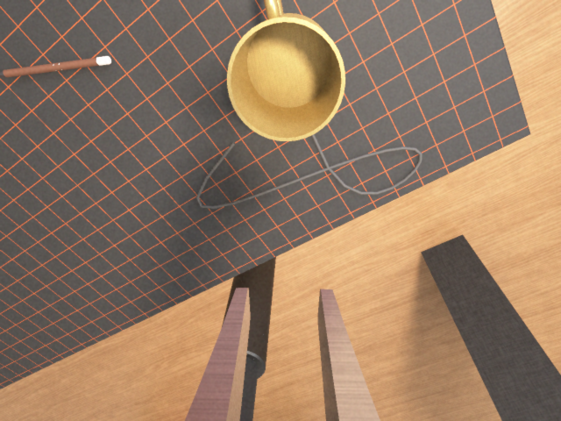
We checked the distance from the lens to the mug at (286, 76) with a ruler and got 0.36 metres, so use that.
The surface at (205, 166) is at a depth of 0.422 metres.
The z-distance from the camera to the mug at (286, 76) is 0.36 metres.
